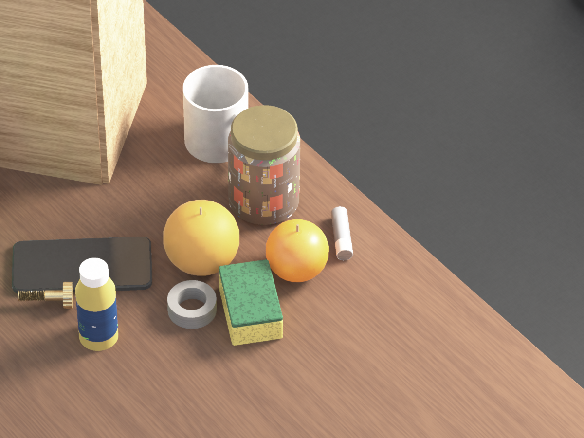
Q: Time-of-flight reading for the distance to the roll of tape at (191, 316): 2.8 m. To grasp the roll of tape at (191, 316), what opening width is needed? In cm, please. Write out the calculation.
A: Distance from the camera = 280.0 cm, as given
Endpoints: (167, 304), (216, 304)
Size in pixels = 216 - 167 = 49 px
Focal length ≈ 2540 px
True size = distance from the camera * size in pixels / focal length = 280.0 * 49 / 2540 = 5.4 cm
